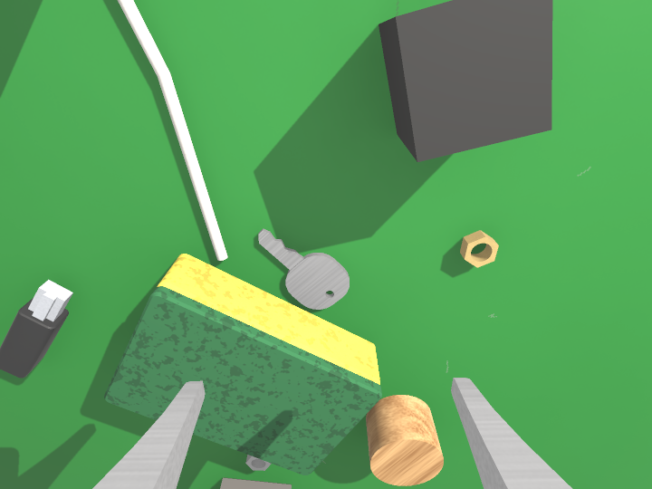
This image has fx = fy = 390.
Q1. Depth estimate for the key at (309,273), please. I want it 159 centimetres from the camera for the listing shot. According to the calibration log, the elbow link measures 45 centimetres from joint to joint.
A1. 17 centimetres

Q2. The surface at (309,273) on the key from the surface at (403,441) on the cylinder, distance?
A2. 9 centimetres

